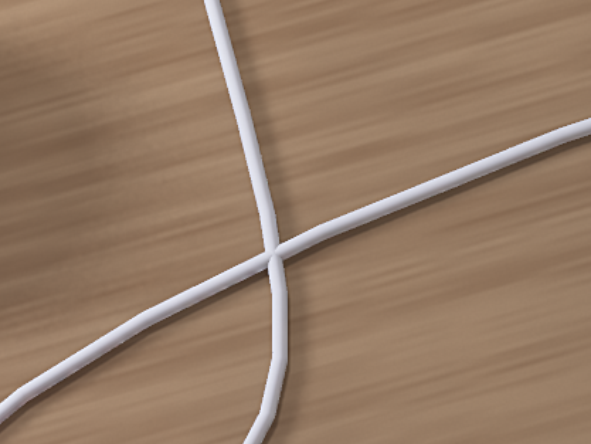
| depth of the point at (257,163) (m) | 1.33 |
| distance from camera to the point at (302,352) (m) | 1.31 |
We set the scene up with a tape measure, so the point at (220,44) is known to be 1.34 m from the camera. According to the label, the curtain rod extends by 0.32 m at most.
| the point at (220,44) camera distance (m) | 1.34 |
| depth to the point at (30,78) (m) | 1.35 |
